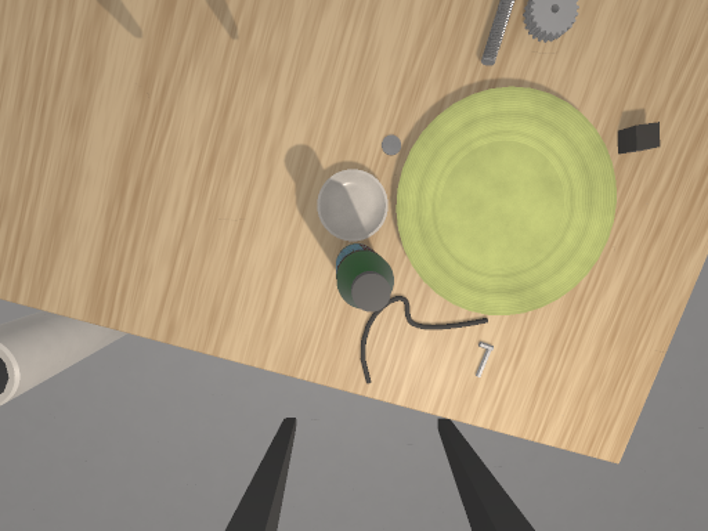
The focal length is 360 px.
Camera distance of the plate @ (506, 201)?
43.9cm
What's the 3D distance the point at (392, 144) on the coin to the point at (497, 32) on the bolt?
16.2cm
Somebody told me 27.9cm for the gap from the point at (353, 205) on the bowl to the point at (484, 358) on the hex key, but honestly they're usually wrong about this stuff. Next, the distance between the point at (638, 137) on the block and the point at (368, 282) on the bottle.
37.7cm
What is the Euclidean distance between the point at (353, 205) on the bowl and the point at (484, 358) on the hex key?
25.5cm
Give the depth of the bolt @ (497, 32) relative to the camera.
39.8cm
